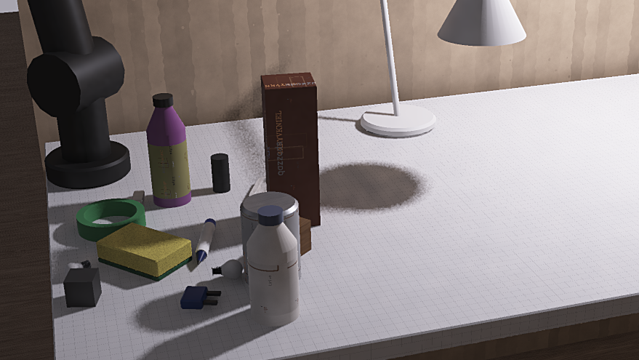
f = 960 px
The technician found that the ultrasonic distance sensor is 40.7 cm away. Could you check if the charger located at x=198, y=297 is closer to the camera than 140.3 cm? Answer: yes
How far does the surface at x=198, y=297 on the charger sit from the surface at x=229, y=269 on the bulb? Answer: Straight line: 7 cm.
